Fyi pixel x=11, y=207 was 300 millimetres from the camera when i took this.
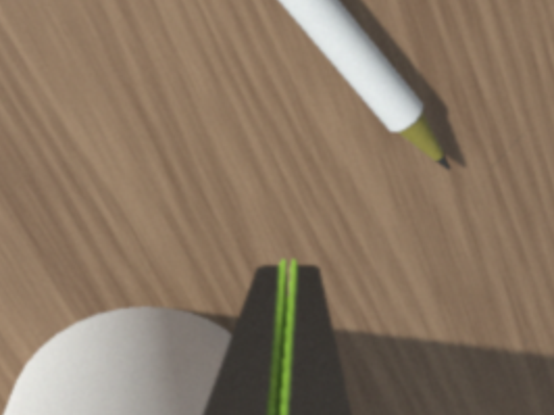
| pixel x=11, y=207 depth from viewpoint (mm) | 300 |
